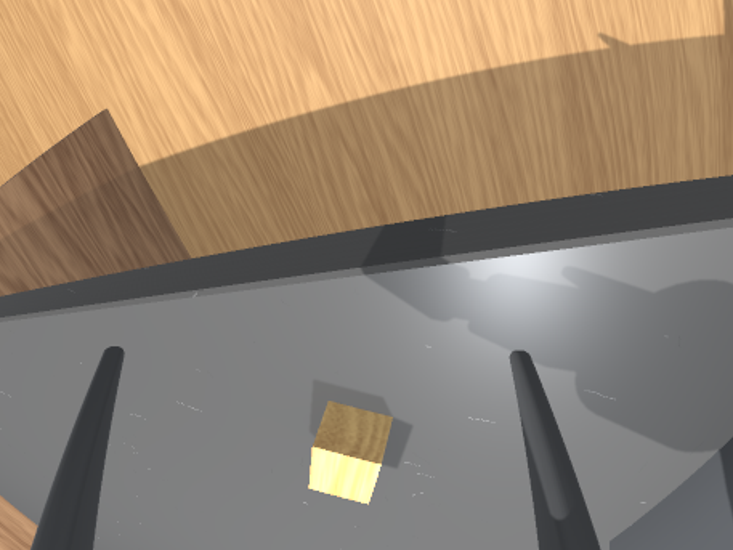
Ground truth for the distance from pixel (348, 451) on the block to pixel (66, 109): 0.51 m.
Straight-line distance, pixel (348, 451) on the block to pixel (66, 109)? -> 0.51 m
